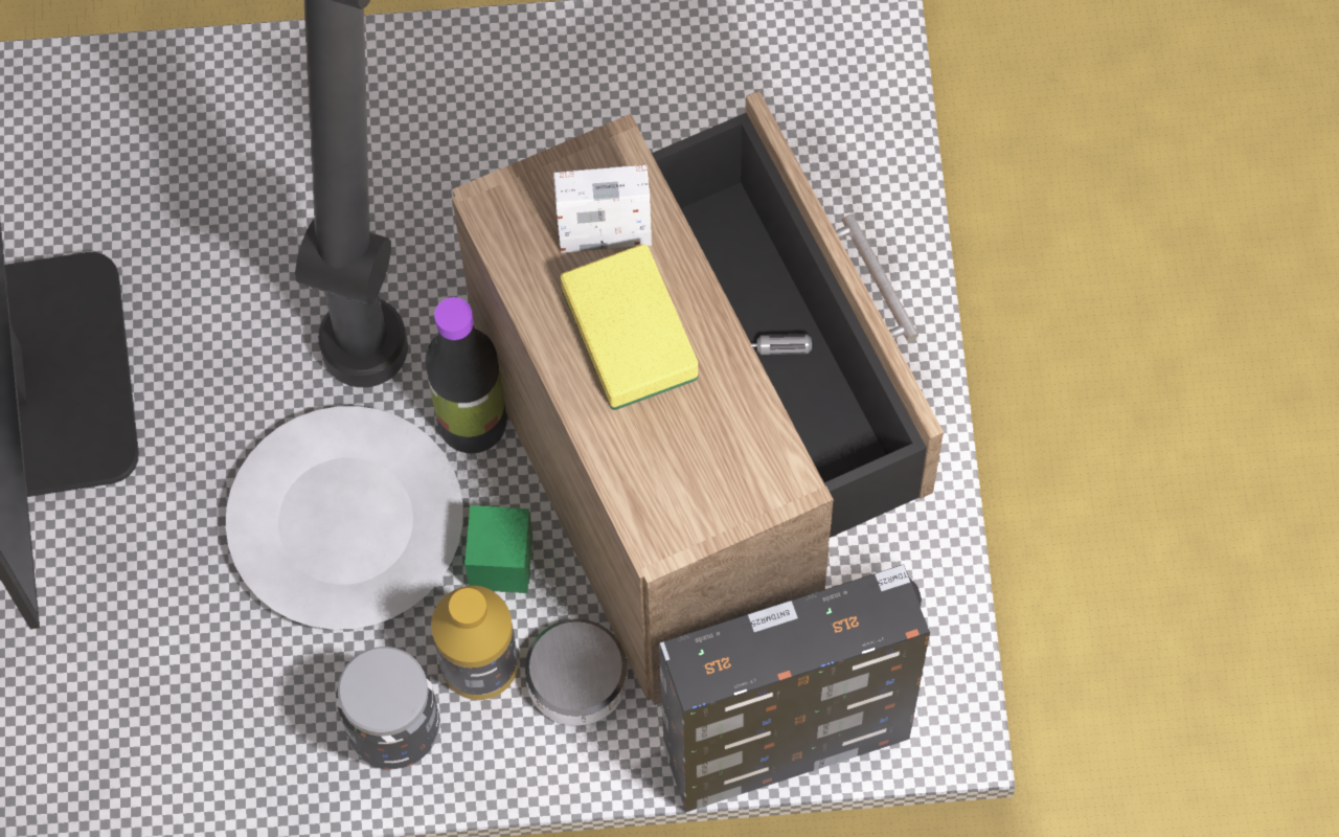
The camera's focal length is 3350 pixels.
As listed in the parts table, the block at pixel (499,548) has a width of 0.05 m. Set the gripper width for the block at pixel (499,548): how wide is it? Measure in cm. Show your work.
Actual size ≈ 5.0 cm (given)
No estimate is needed, so the answer is 5.0 cm.
